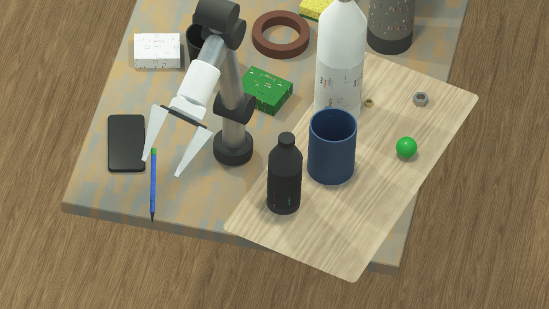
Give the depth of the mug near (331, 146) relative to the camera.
around 16.8ft
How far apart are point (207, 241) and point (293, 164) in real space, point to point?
around 3.7ft
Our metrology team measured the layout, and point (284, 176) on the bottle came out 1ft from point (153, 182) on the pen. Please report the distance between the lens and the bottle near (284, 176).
around 16.6ft
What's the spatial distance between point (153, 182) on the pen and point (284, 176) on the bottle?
1ft
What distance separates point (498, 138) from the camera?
around 21ft
